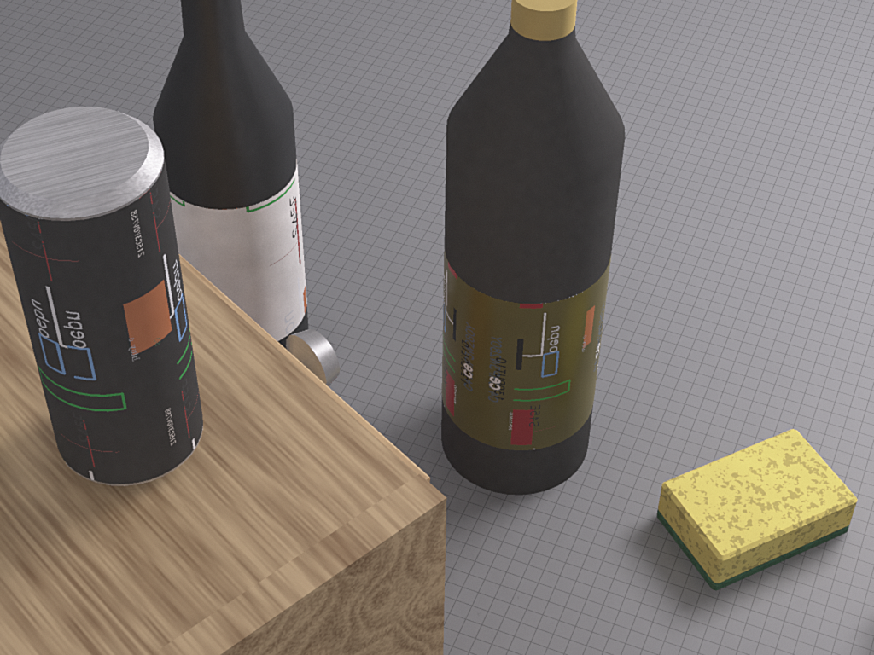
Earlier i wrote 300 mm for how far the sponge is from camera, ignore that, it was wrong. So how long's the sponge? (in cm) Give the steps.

Distance from the camera ≈ 87.8 cm
Endpoints: (676, 542), (833, 472)
Size in pixels = √((833 - 676)² + (542 - 472)²) = 172 px
Focal length ≈ 1570 px
True size = distance from the camera × size in pixels / focal length = 87.8 × 172 / 1570 = 9.6 cm
